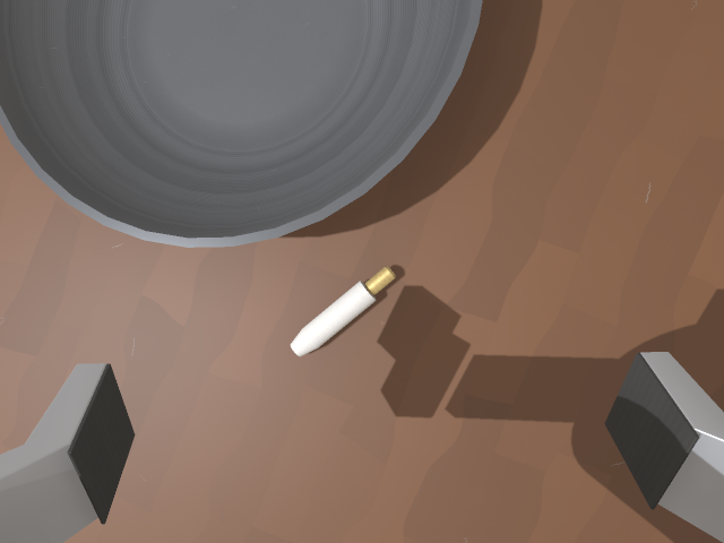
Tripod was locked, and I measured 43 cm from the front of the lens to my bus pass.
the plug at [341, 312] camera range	19 cm
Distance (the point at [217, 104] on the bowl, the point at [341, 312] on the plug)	9 cm
